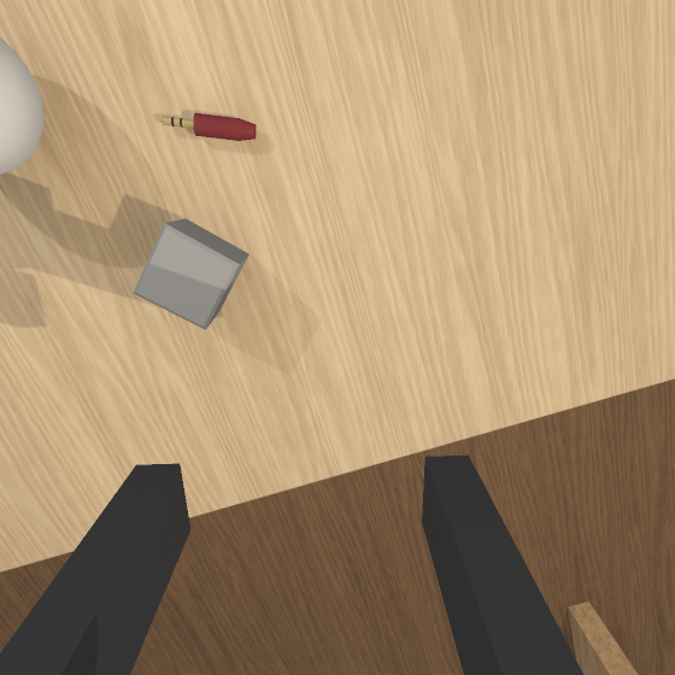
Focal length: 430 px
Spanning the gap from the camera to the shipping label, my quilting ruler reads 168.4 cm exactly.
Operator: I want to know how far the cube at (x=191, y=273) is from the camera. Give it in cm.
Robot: 17.5 cm.
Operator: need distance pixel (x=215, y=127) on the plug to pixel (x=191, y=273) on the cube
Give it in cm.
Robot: 6.3 cm.
